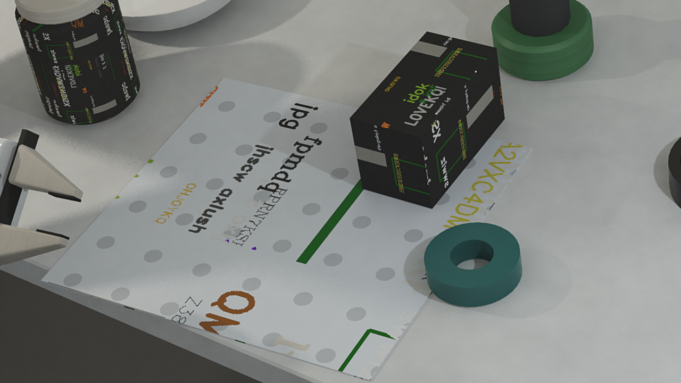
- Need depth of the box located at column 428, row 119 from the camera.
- 1.42 meters
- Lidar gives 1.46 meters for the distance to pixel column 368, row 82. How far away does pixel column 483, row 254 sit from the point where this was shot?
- 1.28 meters
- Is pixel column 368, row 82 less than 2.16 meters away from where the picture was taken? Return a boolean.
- True
